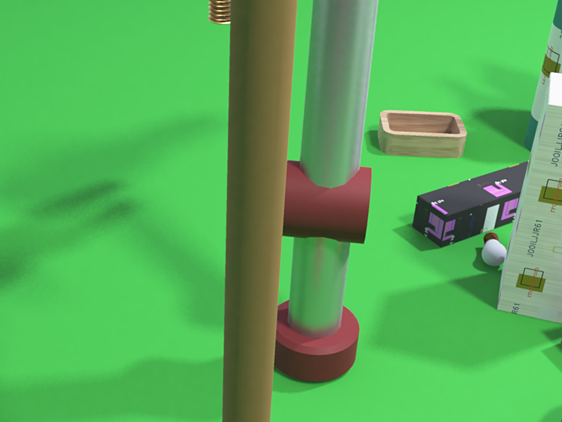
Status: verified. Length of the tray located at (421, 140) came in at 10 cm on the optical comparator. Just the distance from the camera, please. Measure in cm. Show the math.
Real size ≈ 10.0 cm (as stated)
Opposite edges: (378, 132), (466, 136)
Size in pixels = √((466 - 378)² + (136 - 132)²) = 88 px
Focal length ≈ 830 px
Distance = focal length · real size / size in pixels = 830 · 10.0 / 88 = 94.3 cm
